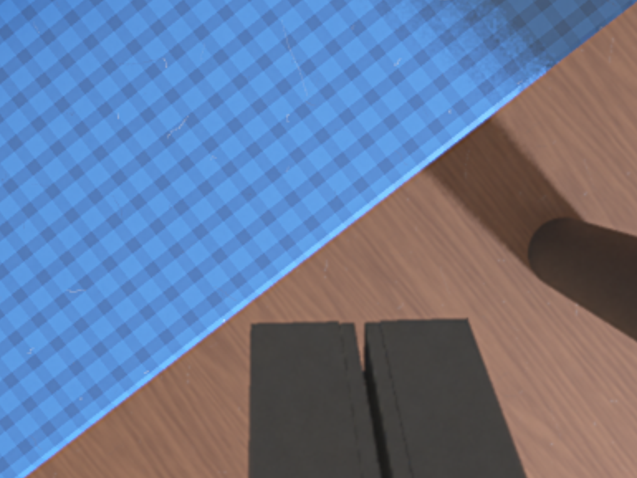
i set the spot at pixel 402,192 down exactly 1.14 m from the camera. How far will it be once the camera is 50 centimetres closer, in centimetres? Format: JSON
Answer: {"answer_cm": 64}
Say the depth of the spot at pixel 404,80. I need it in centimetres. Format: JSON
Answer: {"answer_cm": 30.5}
